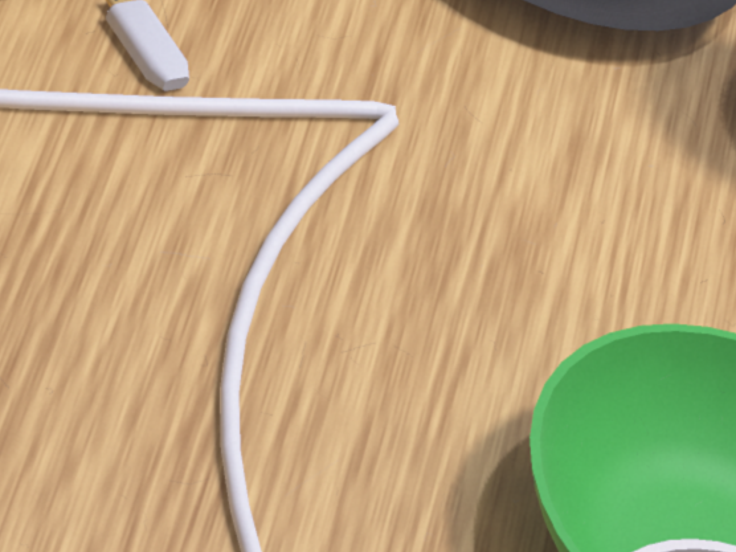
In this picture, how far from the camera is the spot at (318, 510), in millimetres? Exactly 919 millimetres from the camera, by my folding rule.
919 millimetres
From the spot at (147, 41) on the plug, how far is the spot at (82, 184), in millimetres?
54 millimetres
